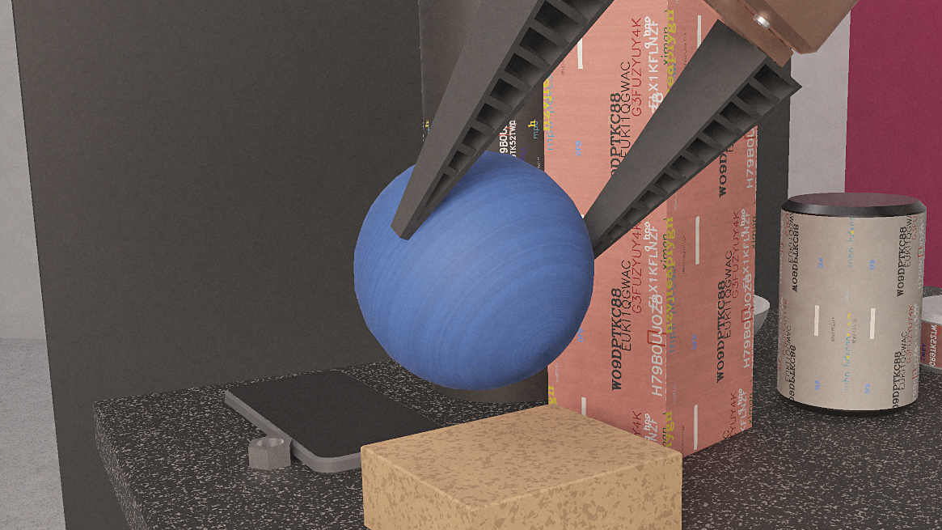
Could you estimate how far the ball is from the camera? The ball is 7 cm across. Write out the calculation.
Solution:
Real size ≈ 7.0 cm, as given
Edge pixels: (357, 295), (591, 250)
Size in pixels = sqrt((591 - 357)^2 + (295 - 250)^2) = 238 px
Focal length ≈ 1130 px
Depth = focal length * real size / size in pixels = 1130 * 7.0 / 238 = 33.2 cm
